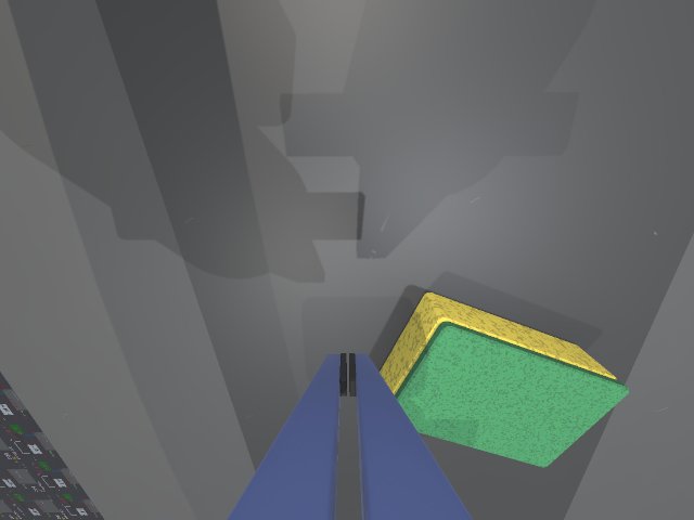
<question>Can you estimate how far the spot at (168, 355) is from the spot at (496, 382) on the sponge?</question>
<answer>Approximately 20.9 cm.</answer>
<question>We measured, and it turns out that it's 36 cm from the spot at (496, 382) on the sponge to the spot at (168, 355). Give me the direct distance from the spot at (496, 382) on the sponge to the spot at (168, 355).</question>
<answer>36 cm.</answer>
